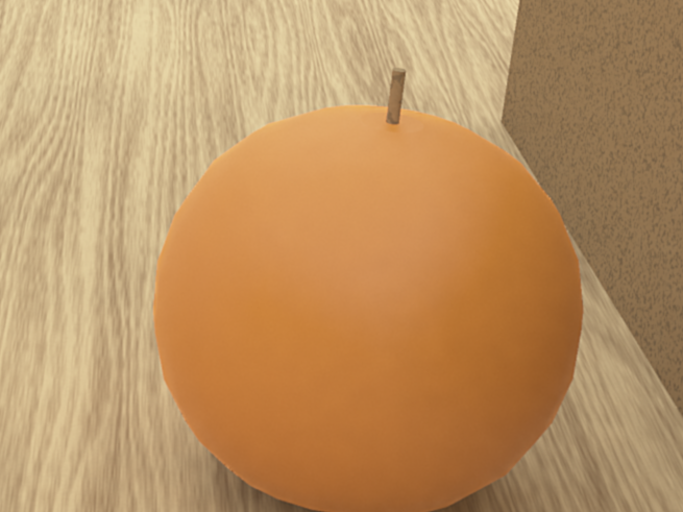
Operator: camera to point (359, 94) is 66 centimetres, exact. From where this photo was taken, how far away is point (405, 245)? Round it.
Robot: ~36 centimetres
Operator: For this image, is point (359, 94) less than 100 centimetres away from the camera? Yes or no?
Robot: Yes
